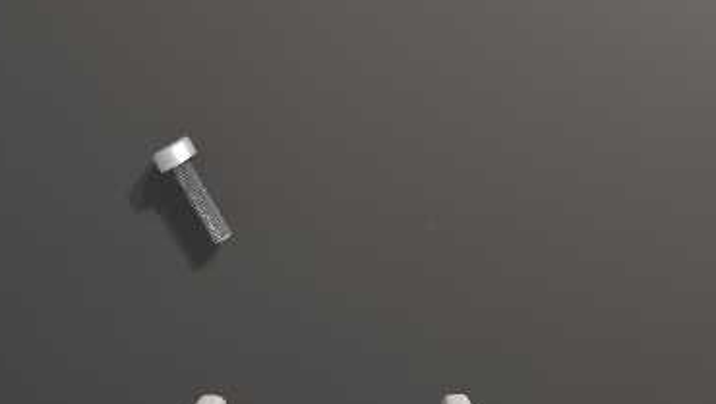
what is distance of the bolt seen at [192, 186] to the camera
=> 24 centimetres
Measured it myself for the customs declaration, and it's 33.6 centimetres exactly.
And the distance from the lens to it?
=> 33.6 centimetres
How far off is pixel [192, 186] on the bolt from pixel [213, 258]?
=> 4.9 centimetres
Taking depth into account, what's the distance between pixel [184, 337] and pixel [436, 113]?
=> 19.8 centimetres
